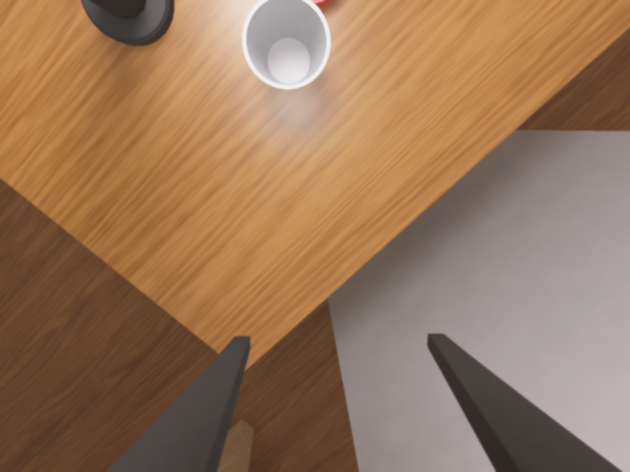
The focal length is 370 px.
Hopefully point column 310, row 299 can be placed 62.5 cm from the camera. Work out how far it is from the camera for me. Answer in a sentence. The camera is separated from point column 310, row 299 by 50.4 cm.
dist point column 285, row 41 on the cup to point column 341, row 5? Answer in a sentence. The straight-line distance between point column 285, row 41 on the cup and point column 341, row 5 is 7.2 cm.
